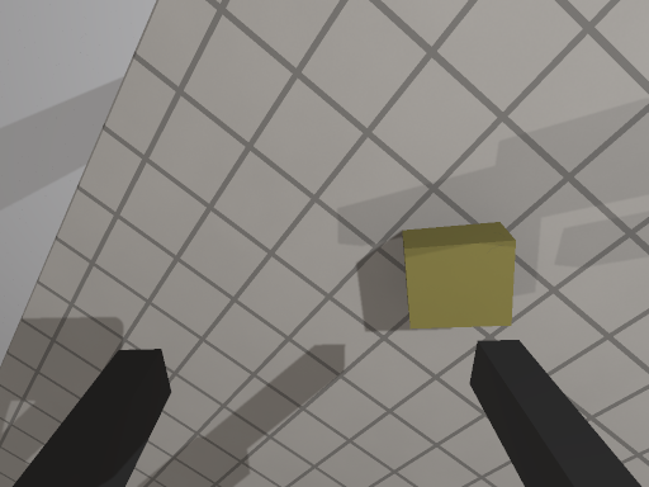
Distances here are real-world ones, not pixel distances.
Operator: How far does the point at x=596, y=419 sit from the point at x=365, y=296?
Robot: 131 mm.
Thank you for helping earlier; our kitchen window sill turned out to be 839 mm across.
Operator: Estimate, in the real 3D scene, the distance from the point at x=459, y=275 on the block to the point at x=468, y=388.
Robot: 79 mm.
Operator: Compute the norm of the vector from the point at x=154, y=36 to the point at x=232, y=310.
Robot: 125 mm.
